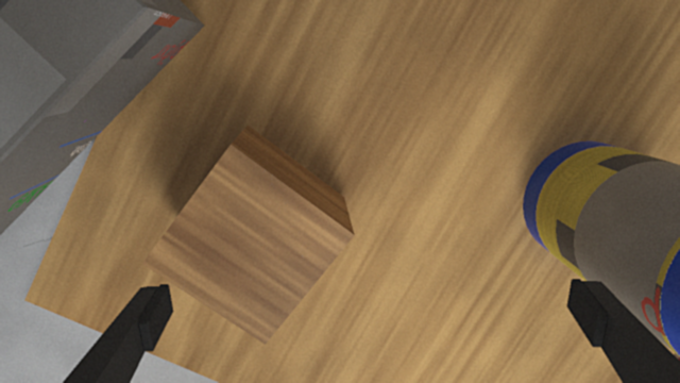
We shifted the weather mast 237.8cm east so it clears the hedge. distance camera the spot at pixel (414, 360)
~26.7cm
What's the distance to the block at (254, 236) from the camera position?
~18.9cm
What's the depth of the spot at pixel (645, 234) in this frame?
~16.4cm
